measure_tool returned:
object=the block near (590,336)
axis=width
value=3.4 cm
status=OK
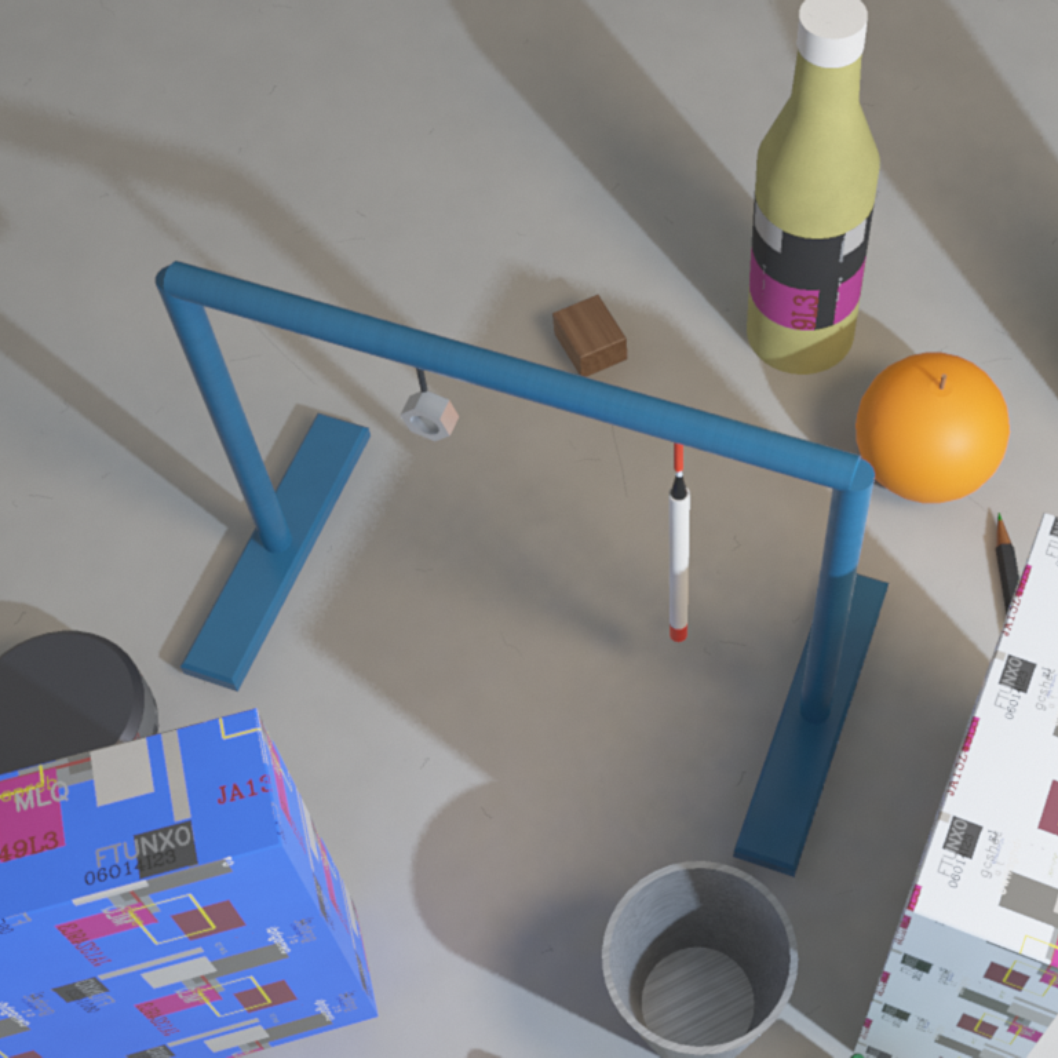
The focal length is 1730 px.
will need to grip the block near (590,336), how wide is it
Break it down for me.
Physical size = 3.4 cm (your figure)
So the width is 3.4 cm.
